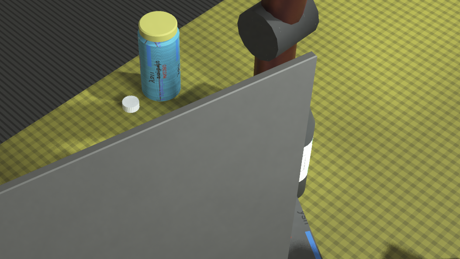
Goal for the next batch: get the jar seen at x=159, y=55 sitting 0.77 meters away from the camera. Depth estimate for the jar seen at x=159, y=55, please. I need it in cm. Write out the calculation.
True size ≈ 6.2 cm
Edges: (139, 56), (179, 55)
Apparent size = √((179 − 139)² + (56 − 55)²) = 40 px
Focal length ≈ 800 px
Depth = focal length × true size / apparent size = 800 × 6.2 / 40 = 124.0 cm
